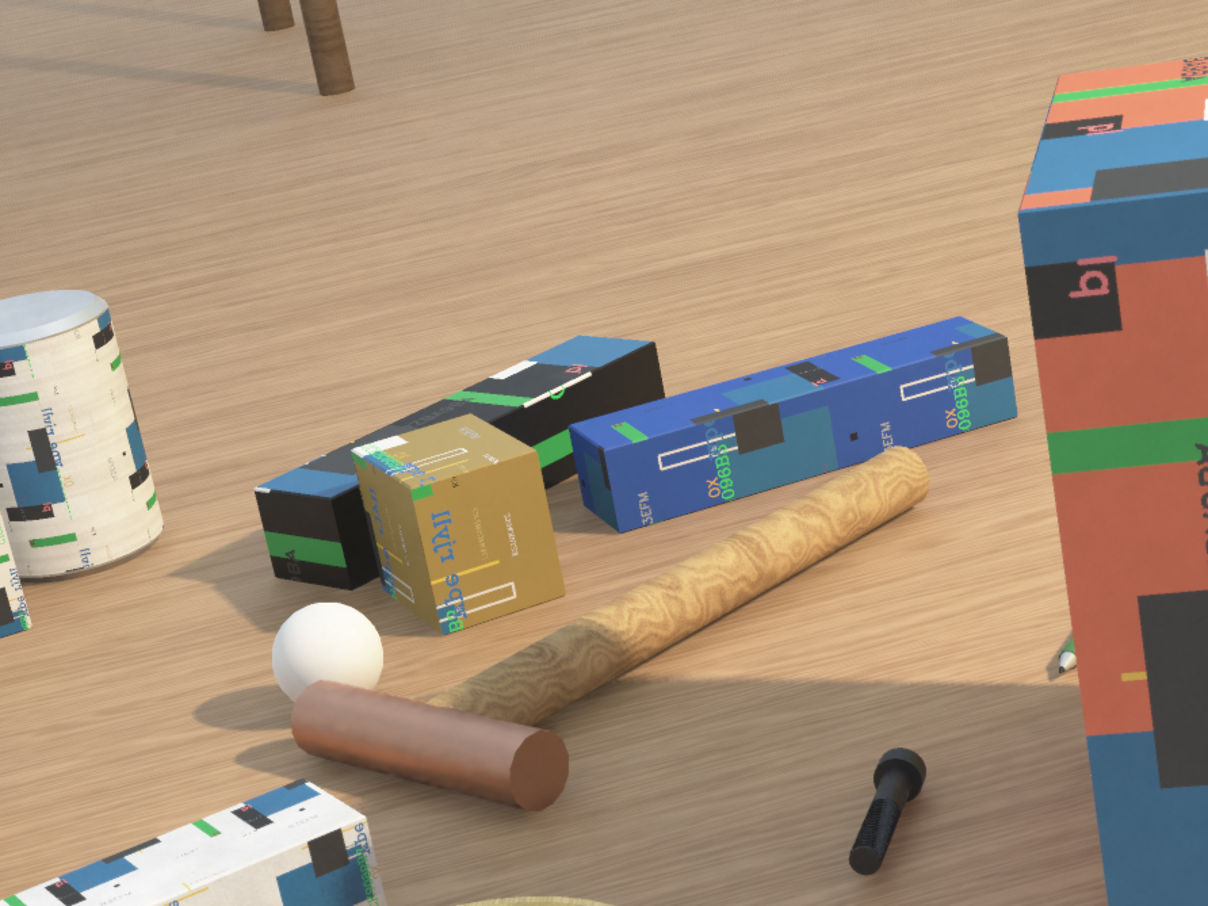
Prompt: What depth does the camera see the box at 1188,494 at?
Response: 72.9 cm

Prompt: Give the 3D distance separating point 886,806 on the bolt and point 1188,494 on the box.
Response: 17.3 cm

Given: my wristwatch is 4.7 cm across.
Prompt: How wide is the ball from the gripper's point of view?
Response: 3.8 cm

